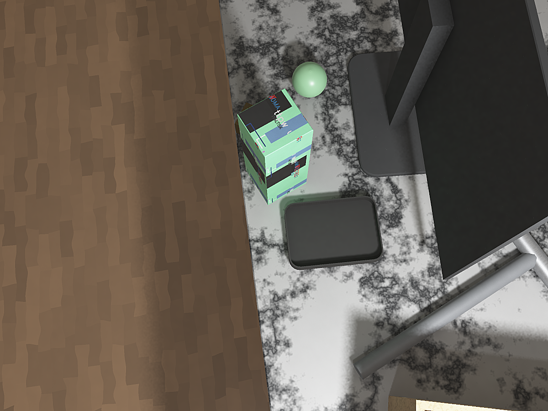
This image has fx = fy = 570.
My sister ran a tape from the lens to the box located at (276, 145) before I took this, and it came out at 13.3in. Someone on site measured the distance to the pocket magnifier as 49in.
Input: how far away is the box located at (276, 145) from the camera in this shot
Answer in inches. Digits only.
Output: 13.3
